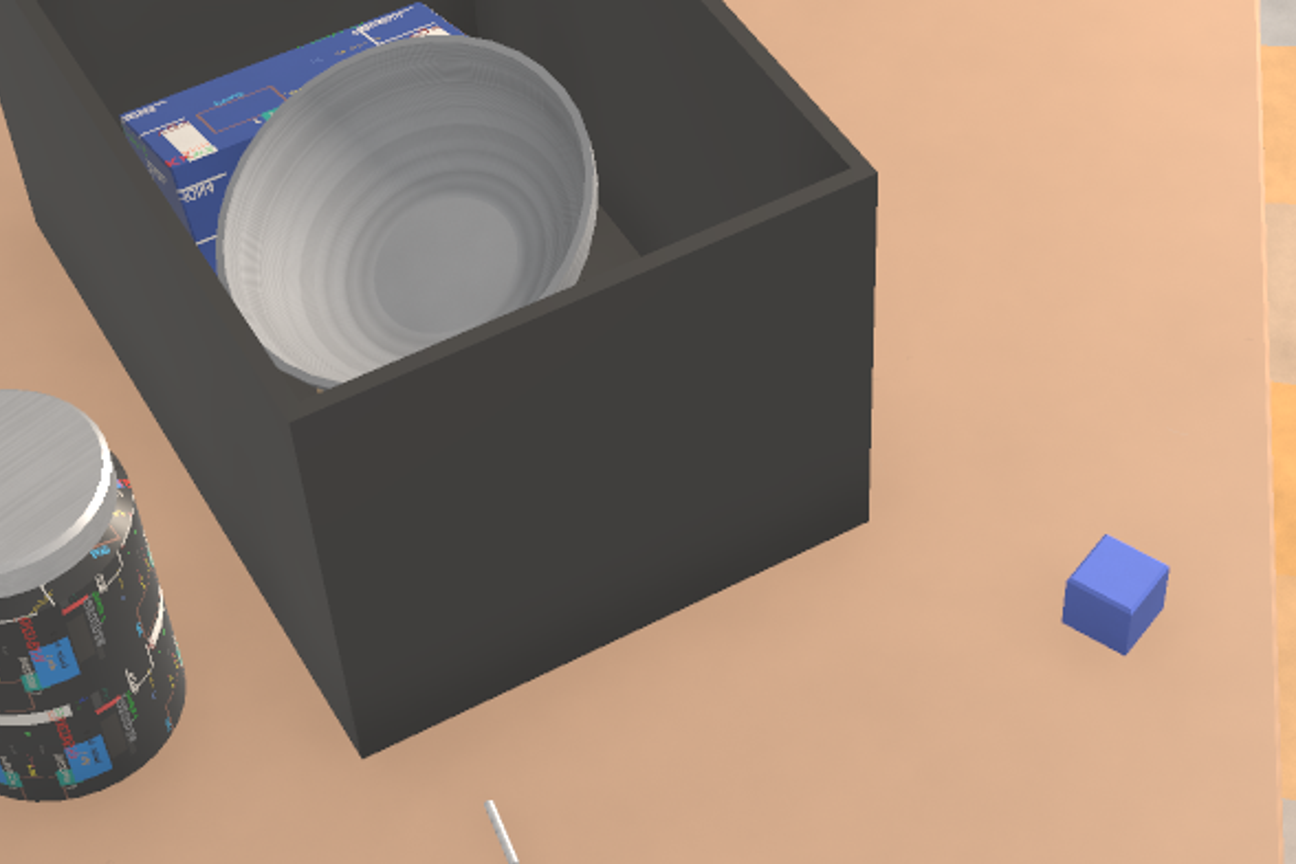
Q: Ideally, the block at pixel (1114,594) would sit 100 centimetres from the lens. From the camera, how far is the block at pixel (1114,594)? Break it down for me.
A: True size ≈ 3.2 cm
Endpoints: (1074, 572), (1155, 616)
Apparent size = √((1155 - 1074)² + (616 - 572)²) = 92 px
Focal length ≈ 2770 px
Distance = focal length × true size / apparent size = 2770 × 3.2 / 92 = 96.3 cm
